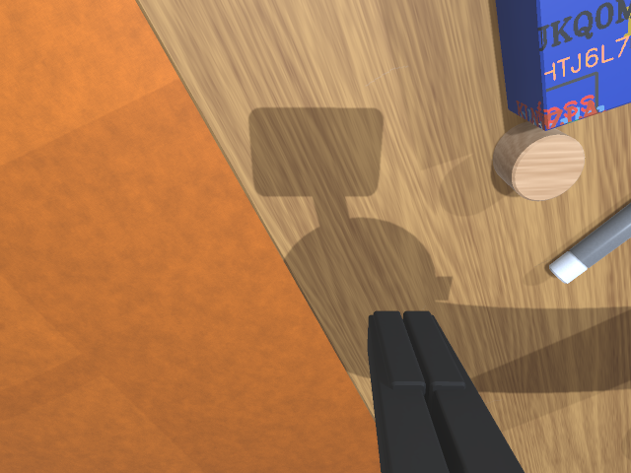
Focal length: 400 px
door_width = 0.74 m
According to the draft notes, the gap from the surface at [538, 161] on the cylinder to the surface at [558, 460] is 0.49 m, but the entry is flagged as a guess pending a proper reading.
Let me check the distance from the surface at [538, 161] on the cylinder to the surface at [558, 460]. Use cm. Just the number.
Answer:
28.4
